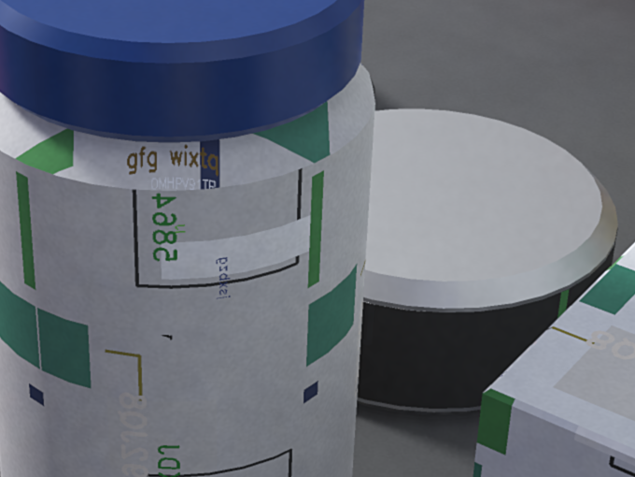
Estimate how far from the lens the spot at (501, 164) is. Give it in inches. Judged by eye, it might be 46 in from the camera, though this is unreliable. Relative to the camera, the spot at (501, 164) sits at a depth of 14.6 in.
